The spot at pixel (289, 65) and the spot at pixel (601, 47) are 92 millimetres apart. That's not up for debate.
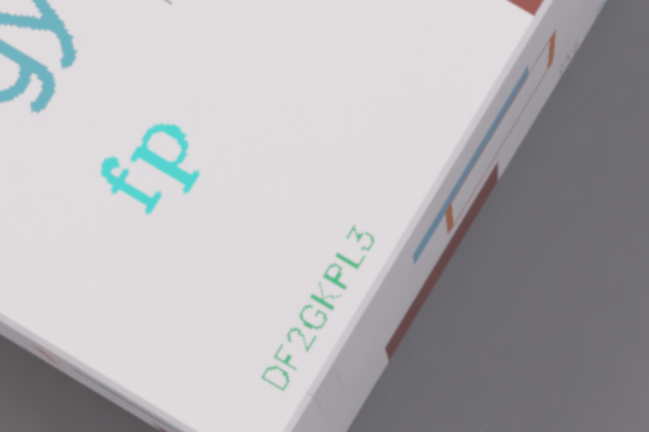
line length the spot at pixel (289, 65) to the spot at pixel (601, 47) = 92 millimetres
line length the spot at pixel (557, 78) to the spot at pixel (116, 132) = 95 millimetres
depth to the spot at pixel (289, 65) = 457 millimetres
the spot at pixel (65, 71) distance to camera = 458 millimetres
